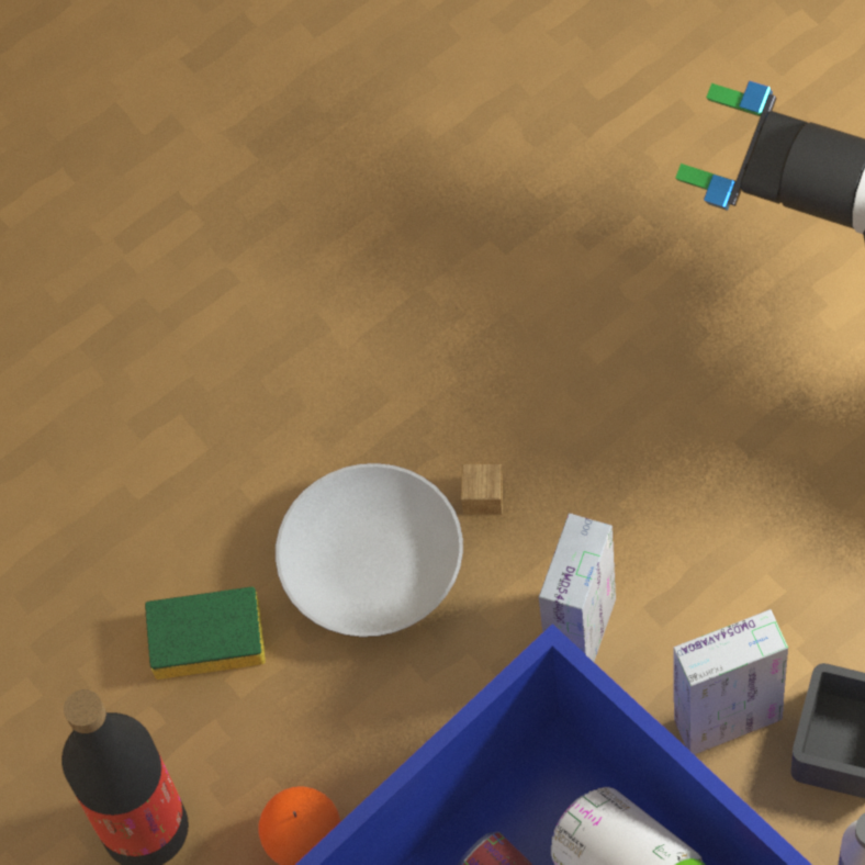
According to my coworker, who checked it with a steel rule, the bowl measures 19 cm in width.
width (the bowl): 19 cm.
